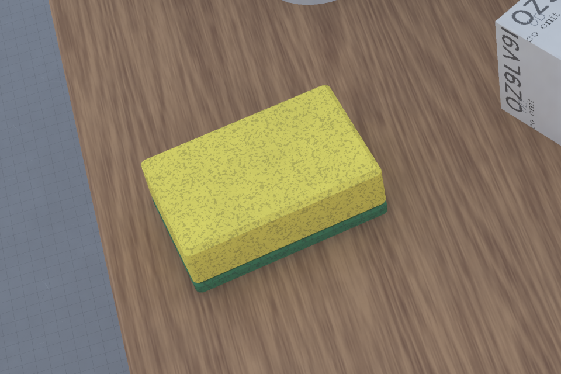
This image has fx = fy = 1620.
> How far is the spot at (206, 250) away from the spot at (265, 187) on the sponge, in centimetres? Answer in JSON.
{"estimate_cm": 3.6}
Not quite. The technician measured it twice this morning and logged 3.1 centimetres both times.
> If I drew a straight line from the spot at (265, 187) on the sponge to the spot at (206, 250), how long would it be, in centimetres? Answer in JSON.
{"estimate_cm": 3.1}
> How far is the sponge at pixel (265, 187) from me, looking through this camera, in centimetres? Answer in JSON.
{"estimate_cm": 56.5}
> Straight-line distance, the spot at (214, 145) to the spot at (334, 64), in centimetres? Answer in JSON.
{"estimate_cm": 7.4}
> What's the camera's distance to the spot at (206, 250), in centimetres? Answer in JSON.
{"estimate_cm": 55.5}
